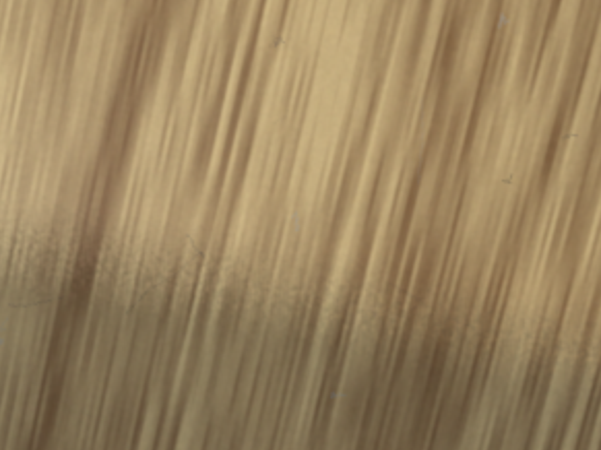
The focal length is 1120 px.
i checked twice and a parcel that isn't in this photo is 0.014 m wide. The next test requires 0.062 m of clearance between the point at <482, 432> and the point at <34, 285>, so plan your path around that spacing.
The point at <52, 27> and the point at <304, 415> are 0.073 m apart.
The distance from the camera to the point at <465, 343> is 0.178 m.
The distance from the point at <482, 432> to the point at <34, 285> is 0.076 m.
